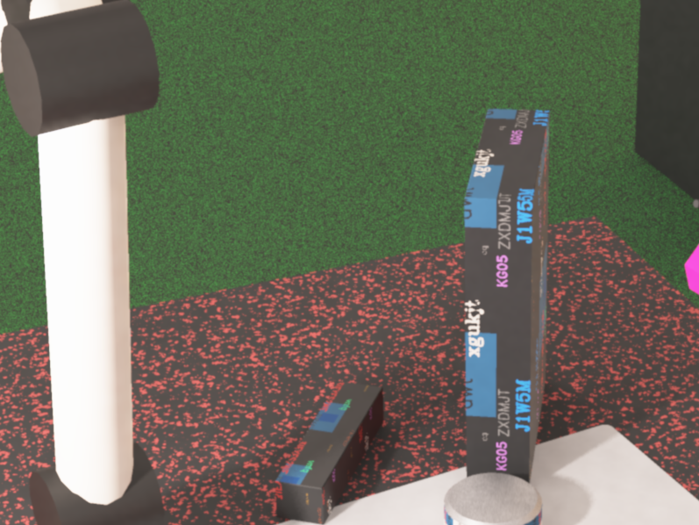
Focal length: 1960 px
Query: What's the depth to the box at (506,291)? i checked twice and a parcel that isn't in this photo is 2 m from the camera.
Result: 1.68 m
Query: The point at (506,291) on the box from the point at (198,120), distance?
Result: 2.46 m
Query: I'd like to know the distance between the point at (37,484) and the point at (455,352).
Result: 0.56 m
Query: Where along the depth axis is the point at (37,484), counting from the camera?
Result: 1.56 m
